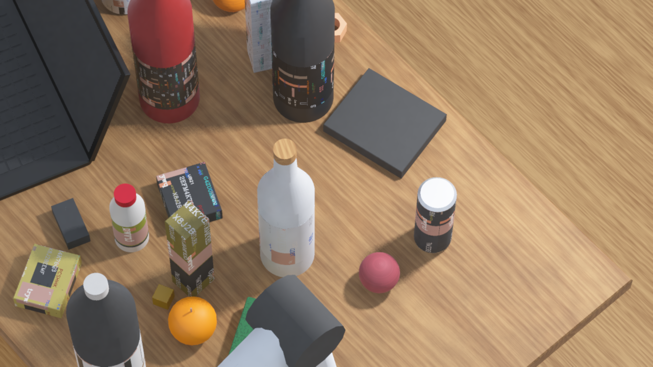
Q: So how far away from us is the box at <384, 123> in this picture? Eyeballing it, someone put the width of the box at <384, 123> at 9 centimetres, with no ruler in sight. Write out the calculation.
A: True span: about 13.9 cm
Edge pixels: (344, 98), (425, 147)
Span in the image = sqrt((425 - 344)^2 + (147 - 98)^2) = 95 px
Focal length: about 2220 px
Distance from the camera = focal length * true span / span in the image = 2220 * 13.9 / 95 = 324.8 cm
